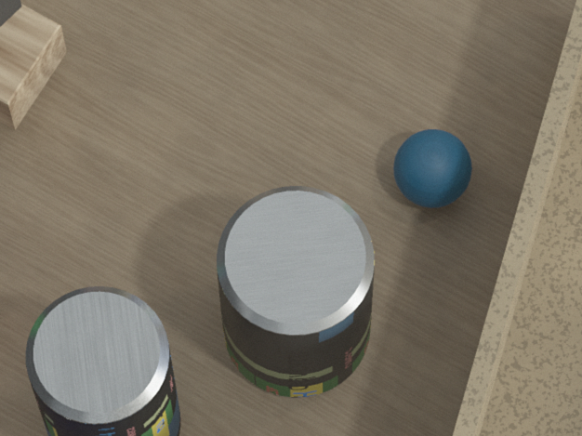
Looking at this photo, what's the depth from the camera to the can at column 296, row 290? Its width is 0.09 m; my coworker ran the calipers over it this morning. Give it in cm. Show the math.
Actual size = 9.0 cm (from the question)
Edge pixels: (219, 291), (372, 291)
Size in pixels = 372 - 219 = 153 px
Focal length ≈ 2770 px
Depth = focal length * actual size / size in pixels = 2770 * 9.0 / 153 = 162.9 cm
